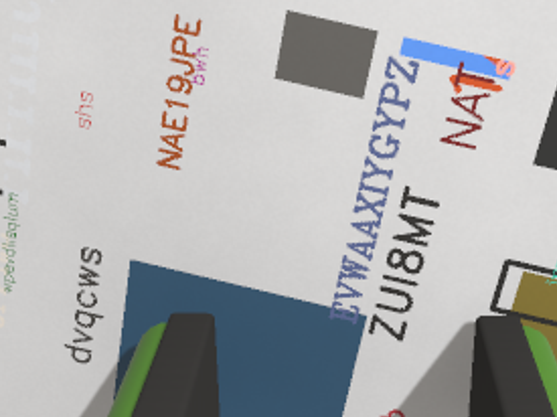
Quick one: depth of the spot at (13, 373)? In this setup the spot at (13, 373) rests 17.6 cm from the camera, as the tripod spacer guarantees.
17.6 cm
